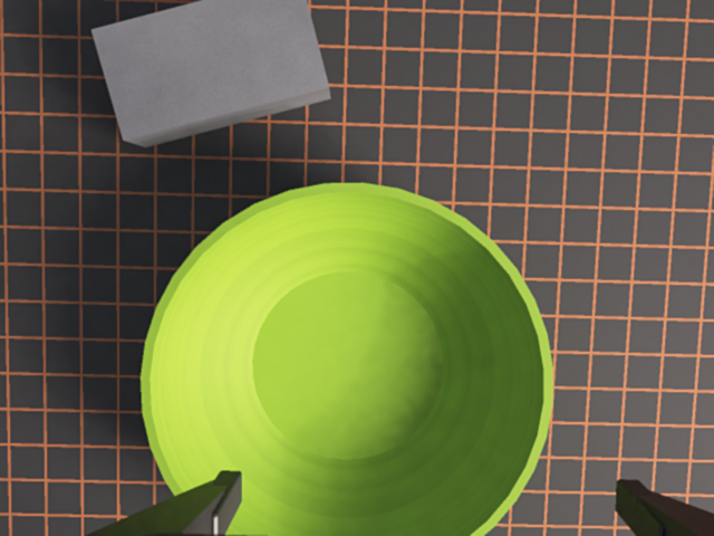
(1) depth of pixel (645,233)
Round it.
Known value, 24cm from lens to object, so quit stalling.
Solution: 24cm
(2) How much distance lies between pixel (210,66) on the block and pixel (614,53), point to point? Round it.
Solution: approximately 15cm
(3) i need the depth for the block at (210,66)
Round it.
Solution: approximately 21cm
